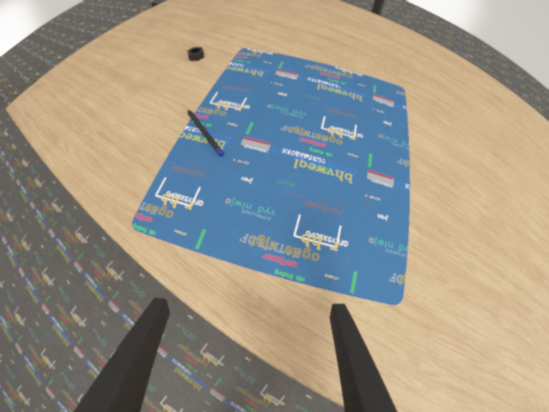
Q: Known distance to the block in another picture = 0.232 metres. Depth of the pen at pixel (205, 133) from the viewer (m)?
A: 0.403 metres
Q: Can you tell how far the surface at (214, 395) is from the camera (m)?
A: 0.925 metres
